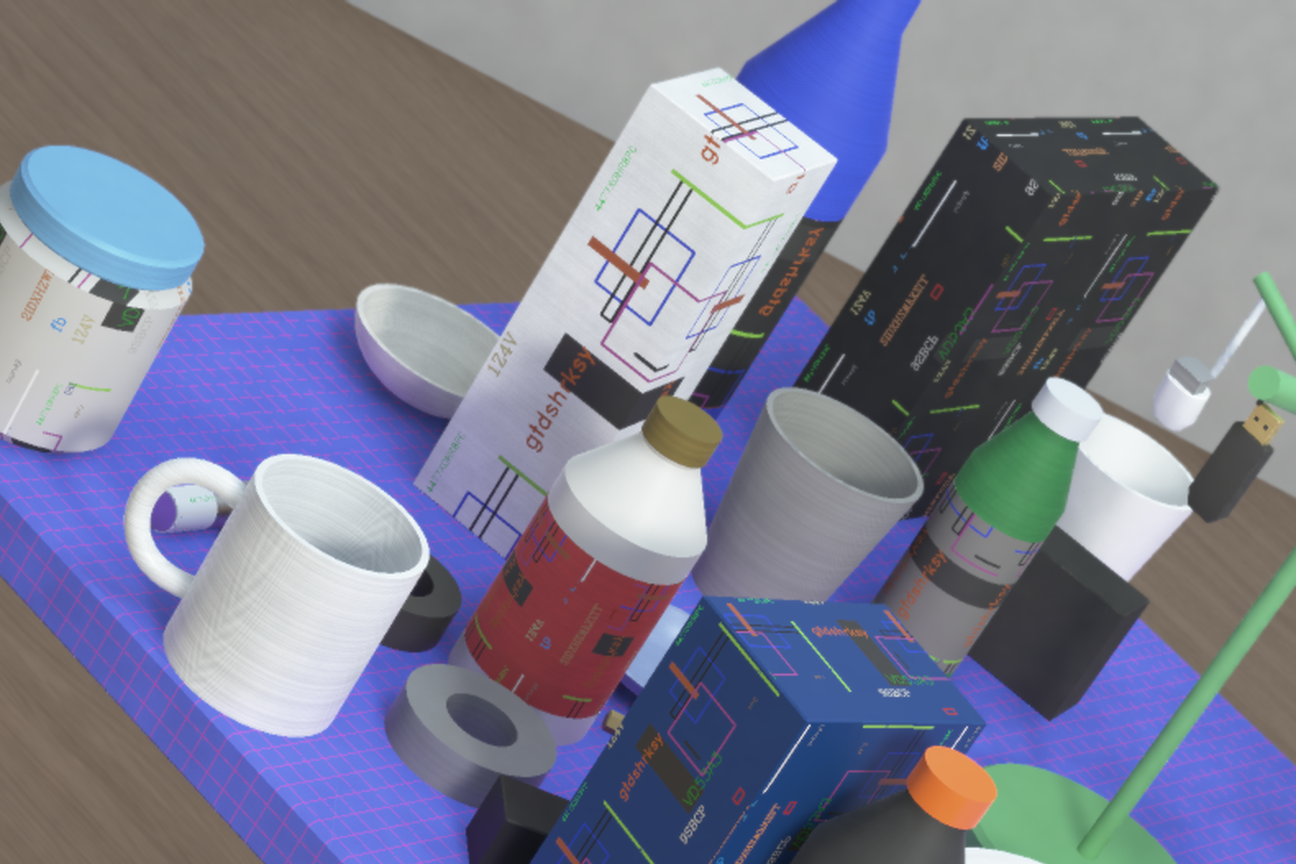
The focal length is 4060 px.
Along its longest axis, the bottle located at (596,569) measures 0.5 feet.
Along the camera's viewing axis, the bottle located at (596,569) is 5.3 feet out.
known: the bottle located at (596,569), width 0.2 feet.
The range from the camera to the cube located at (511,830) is 4.8 feet.
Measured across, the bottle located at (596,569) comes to 0.2 feet.
